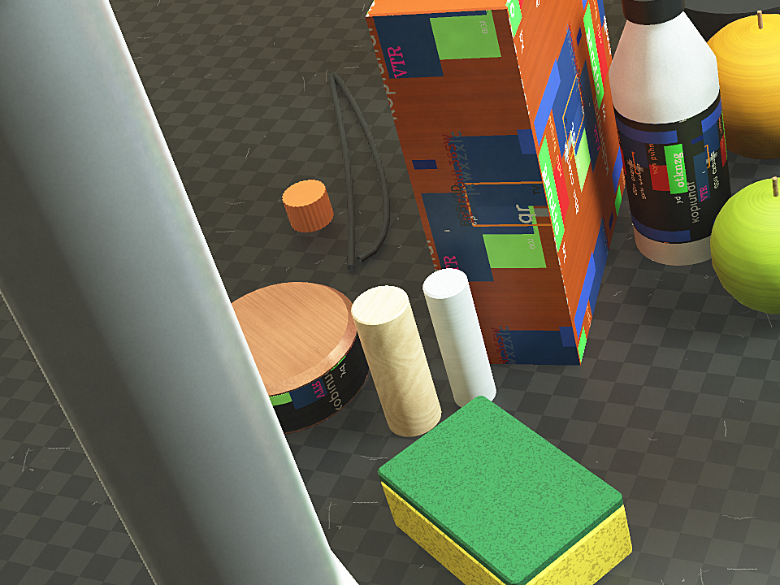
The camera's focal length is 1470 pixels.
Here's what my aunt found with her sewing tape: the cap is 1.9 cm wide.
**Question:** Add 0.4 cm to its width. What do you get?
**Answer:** 2.3 cm

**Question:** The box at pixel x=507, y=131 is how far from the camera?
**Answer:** 48.4 cm

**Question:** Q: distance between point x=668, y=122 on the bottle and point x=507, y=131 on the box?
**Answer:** 8.1 cm

